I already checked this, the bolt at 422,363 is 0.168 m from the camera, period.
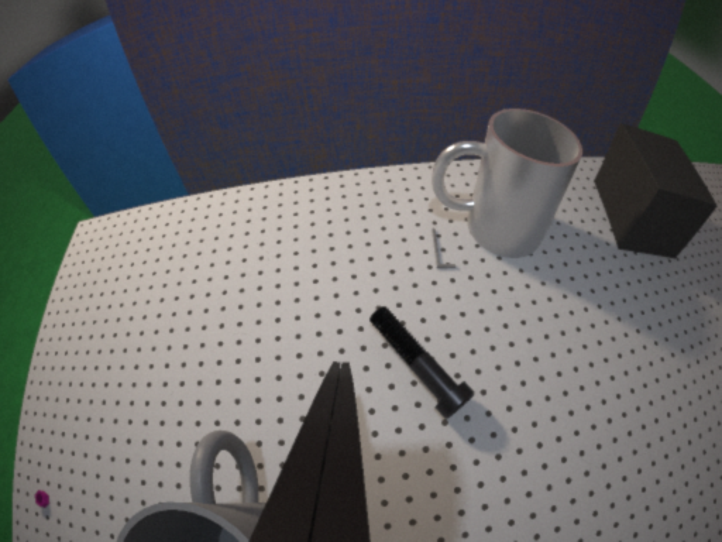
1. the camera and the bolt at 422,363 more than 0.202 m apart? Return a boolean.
false
